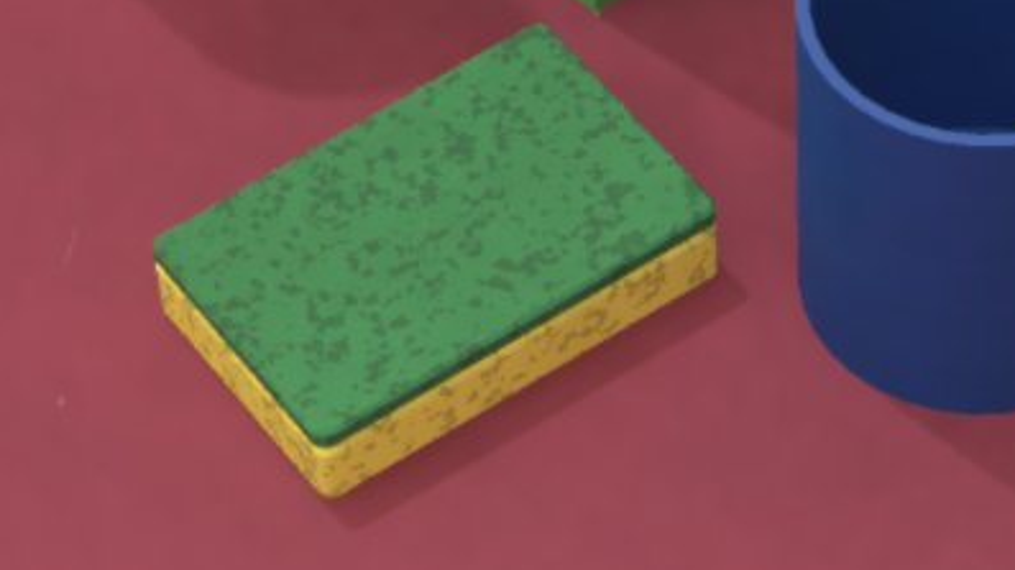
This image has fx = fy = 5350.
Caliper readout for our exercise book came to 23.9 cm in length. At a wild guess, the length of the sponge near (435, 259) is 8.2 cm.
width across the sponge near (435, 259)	7.3 cm.
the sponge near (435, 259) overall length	11.1 cm.
